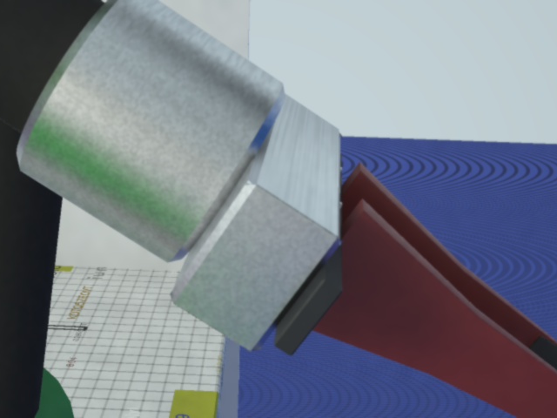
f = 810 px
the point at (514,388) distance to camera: 25.8 cm
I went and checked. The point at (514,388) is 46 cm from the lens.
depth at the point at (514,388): 46 cm
